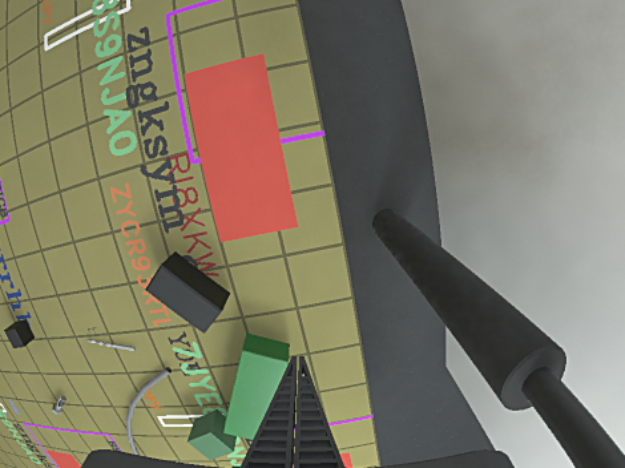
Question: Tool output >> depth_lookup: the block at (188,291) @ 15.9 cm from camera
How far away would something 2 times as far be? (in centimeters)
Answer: 31.8 cm.

